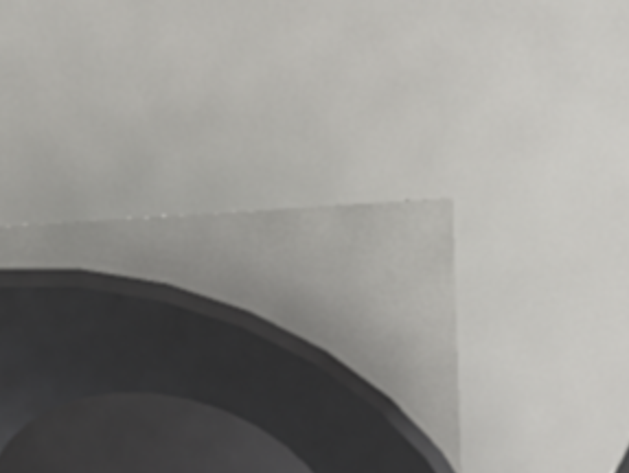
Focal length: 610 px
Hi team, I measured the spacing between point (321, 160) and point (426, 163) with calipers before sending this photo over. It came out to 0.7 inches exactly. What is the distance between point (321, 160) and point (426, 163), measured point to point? 0.7 inches
